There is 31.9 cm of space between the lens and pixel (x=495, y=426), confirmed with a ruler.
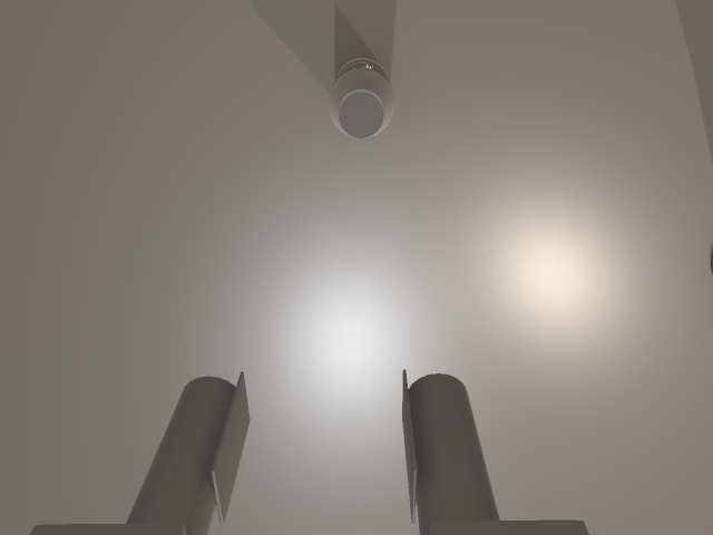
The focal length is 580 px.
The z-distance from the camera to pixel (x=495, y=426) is 31.9 cm.
